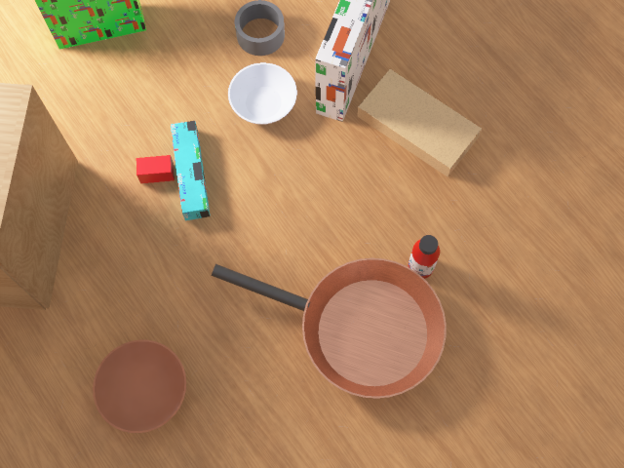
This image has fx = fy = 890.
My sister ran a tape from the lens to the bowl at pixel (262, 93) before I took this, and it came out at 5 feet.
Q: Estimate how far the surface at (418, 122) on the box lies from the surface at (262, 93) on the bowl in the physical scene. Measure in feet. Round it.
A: I get 1 foot.
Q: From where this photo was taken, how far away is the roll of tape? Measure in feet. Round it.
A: The camera is 5 feet from the roll of tape.
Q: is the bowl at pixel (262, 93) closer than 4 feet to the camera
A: No
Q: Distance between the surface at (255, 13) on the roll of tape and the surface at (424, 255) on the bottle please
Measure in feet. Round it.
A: 2 feet
